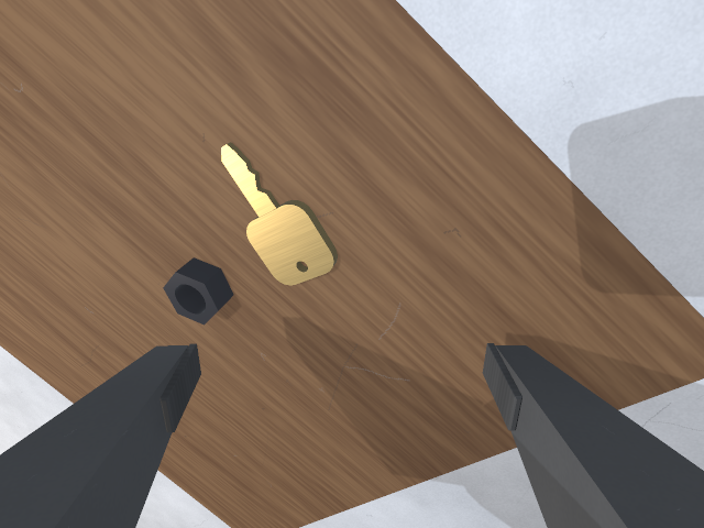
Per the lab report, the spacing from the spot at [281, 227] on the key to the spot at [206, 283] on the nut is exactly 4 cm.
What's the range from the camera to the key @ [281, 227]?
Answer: 15 cm
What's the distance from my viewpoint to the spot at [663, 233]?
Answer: 12 cm
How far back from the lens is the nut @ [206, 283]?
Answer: 17 cm
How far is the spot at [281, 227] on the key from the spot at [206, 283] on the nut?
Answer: 4 cm
